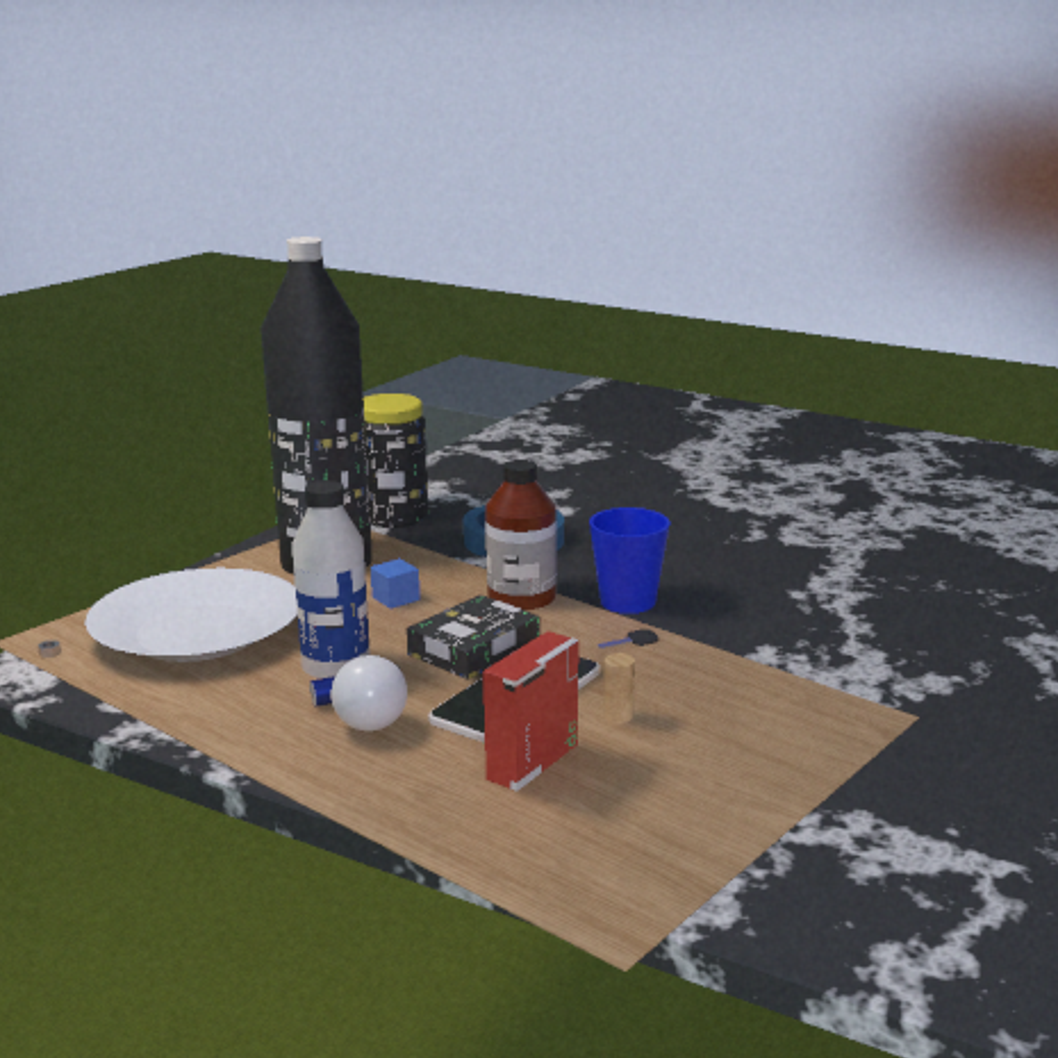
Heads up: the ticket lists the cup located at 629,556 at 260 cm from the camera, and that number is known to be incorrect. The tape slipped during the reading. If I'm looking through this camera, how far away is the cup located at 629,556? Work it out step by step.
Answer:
Actual span ~ 5.9 cm
Edge pixels: (594, 560), (660, 560)
Apparent span = 660 - 594 = 66 px
Focal length ~ 1370 px
Distance = focal length * actual span / apparent span = 1370 * 5.9 / 66 = 122.5 cm
